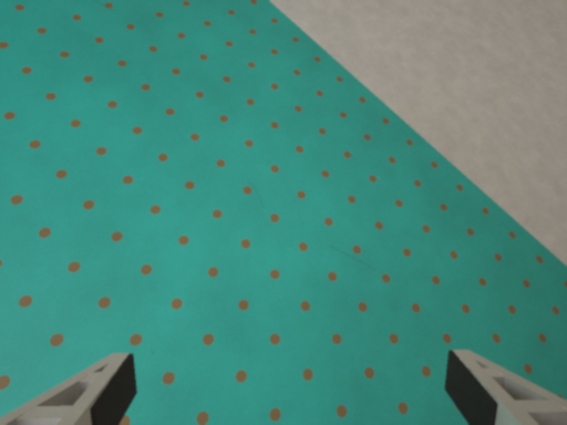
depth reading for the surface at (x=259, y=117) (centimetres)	25.1
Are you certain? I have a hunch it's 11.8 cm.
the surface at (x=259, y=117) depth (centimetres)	25.1
